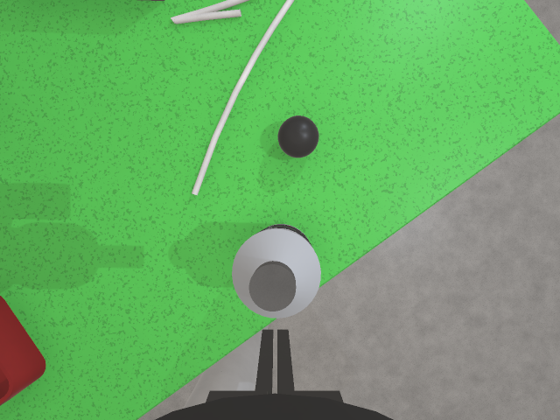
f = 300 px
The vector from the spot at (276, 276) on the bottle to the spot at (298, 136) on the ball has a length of 15.2cm.
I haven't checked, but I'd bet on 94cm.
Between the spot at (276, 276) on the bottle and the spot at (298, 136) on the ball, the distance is 15.2cm.
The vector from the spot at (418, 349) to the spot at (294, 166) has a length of 117.6cm.
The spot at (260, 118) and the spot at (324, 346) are 110.3cm apart.
